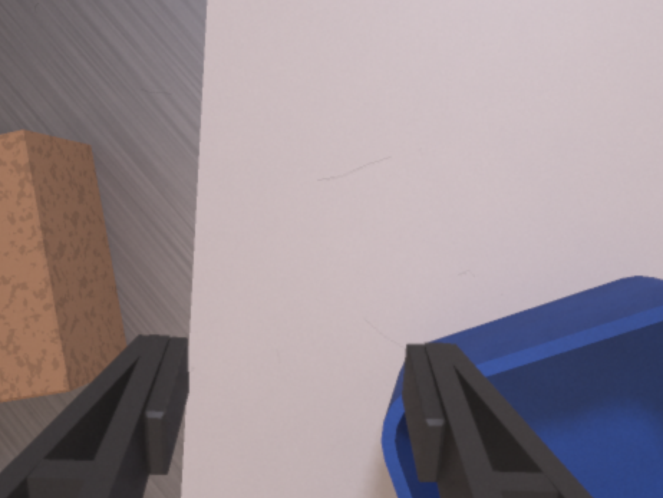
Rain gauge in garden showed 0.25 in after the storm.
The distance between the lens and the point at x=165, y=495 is 9.9 in.
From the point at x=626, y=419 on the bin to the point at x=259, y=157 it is 5.3 in.
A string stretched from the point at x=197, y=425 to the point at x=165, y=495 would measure 1 in.
